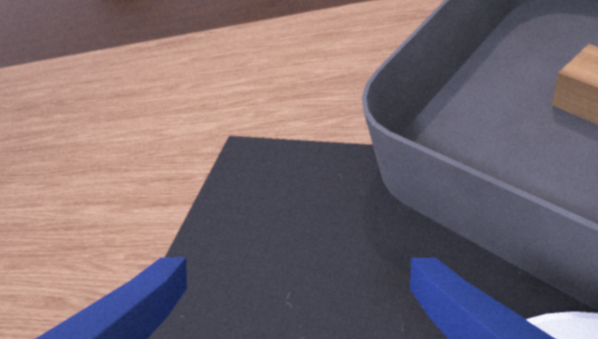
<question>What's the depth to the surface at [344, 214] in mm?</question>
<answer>~329 millimetres.</answer>
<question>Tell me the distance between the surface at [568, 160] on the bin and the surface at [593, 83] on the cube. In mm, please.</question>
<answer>~53 millimetres.</answer>
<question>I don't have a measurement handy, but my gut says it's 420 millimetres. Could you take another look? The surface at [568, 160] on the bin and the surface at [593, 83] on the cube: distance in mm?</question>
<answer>~53 millimetres.</answer>
